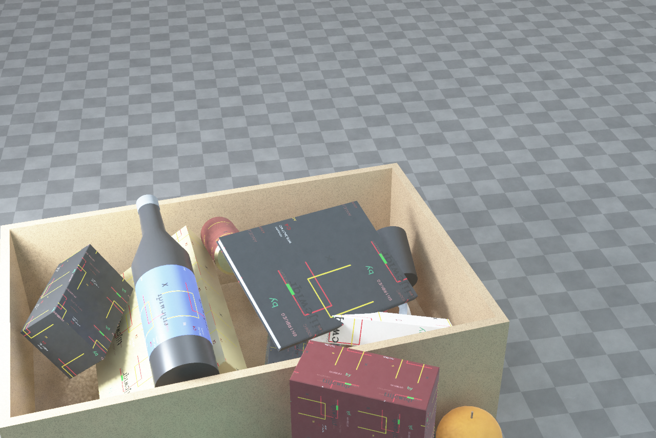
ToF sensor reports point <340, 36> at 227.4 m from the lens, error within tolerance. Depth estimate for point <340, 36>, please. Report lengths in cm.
I think there's been a mix-up: it looks like 227.4 cm, not 227.4 m.
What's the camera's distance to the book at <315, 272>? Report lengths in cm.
Approx. 118.4 cm.
